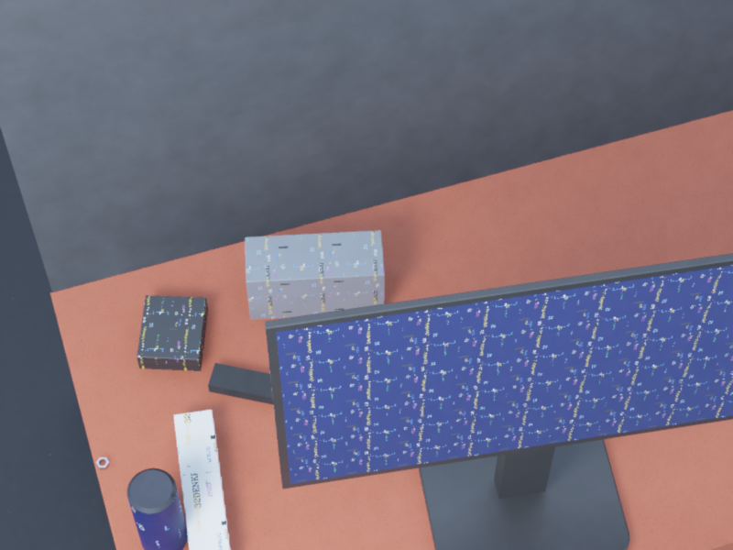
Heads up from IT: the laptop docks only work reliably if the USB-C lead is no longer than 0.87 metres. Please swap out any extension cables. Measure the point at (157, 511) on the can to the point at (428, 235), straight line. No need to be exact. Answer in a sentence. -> Measured point to point, the point at (157, 511) on the can and the point at (428, 235) are 0.5 metres apart.
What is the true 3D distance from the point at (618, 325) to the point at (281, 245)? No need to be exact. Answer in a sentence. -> Measured in 3D, the distance from the point at (618, 325) to the point at (281, 245) is 0.5 metres.
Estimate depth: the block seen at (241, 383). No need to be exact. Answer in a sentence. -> The camera sees the block seen at (241, 383) at a depth of 1.9 metres.
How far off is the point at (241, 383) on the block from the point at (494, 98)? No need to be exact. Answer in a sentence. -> The segment joining the point at (241, 383) on the block and the point at (494, 98) has a length of 0.8 metres.
